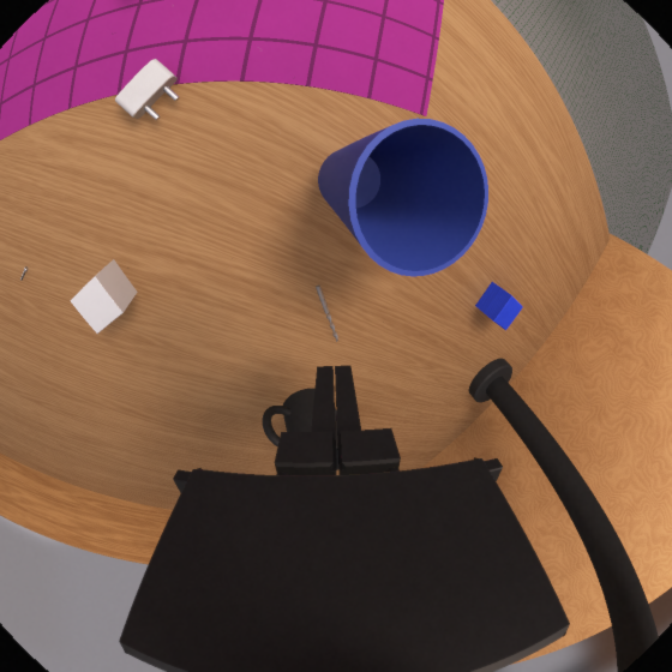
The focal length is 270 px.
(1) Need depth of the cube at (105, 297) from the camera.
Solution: 0.155 m, roughly.
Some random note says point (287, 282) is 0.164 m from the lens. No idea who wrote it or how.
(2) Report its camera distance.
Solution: 0.237 m.
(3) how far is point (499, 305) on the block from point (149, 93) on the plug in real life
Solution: It's about 0.393 m.
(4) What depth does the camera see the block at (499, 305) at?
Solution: I'd say 0.288 m.
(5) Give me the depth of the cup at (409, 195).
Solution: Close to 0.172 m.
